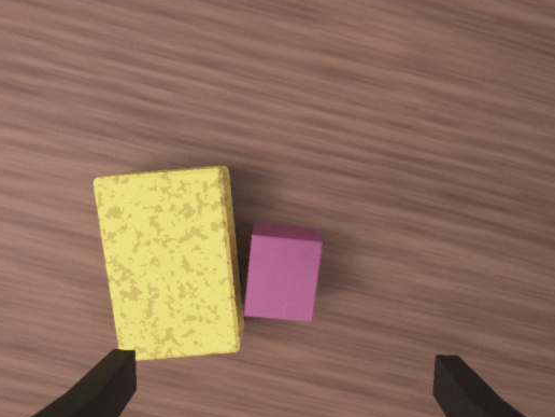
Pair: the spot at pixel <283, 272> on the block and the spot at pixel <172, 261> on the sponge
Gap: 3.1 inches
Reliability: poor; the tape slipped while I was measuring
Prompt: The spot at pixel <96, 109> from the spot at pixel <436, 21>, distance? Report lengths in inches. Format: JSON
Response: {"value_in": 7.9}

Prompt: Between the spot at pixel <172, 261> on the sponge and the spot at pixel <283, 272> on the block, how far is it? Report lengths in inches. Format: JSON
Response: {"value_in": 2.3}

